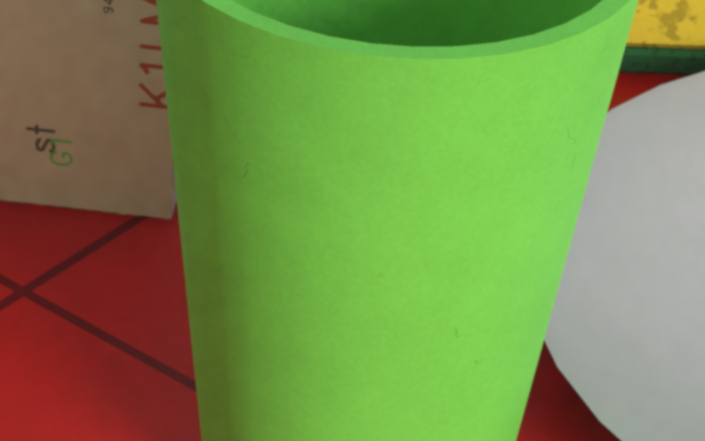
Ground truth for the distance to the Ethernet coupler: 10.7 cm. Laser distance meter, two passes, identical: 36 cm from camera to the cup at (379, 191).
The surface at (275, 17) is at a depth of 41.8 cm.
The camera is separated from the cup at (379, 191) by 36 cm.
